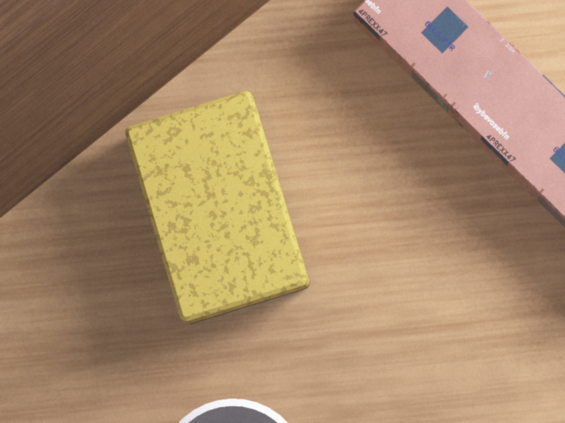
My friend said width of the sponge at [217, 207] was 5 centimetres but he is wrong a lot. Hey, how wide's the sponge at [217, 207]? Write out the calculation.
Distance from the camera ≈ 138.8 cm
Opposite edges: (153, 227), (280, 188)
Apparent size = √((280 − 153)² + (227 − 188)²) = 133 px
Focal length ≈ 2900 px
Physical size = distance from the camera × apparent size / focal length = 138.8 × 133 / 2900 = 6.4 cm
